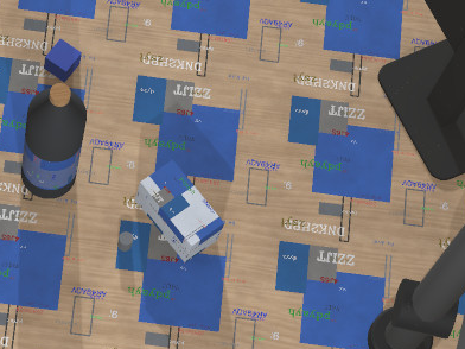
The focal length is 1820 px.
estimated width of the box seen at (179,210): 0.09 m
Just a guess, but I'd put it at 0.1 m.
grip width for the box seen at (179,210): 0.09 m
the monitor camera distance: 2.88 m
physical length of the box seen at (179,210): 0.14 m
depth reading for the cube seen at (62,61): 2.92 m
